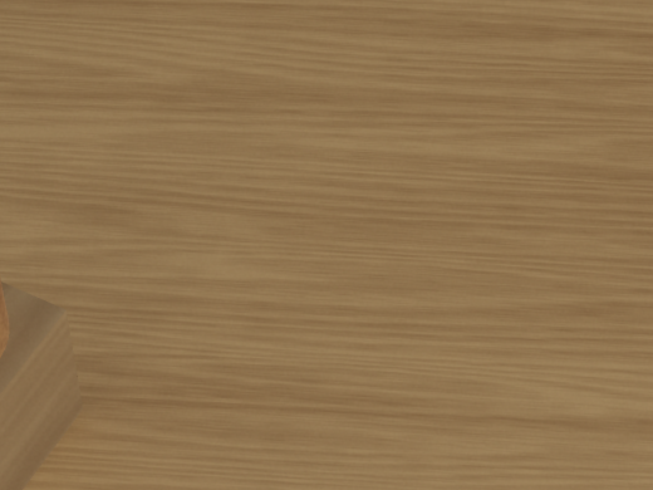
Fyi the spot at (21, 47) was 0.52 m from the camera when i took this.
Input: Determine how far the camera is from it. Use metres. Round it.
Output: 0.52 m
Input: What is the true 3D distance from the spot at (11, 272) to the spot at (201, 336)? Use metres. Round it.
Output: 0.05 m
